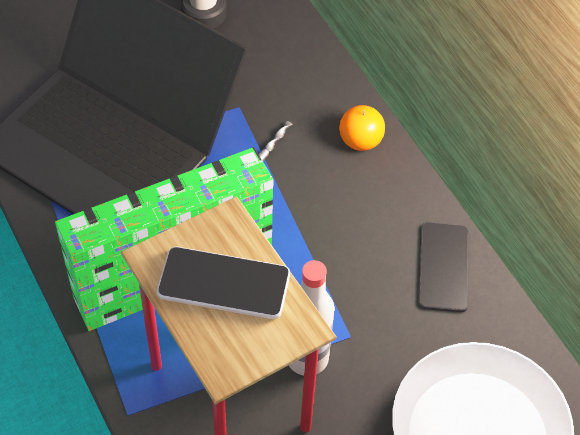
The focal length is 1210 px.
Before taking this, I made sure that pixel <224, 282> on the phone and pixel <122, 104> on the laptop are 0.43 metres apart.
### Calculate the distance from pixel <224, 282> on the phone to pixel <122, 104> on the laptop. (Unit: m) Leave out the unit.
0.43

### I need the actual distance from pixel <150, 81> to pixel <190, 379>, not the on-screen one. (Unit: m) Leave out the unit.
0.36

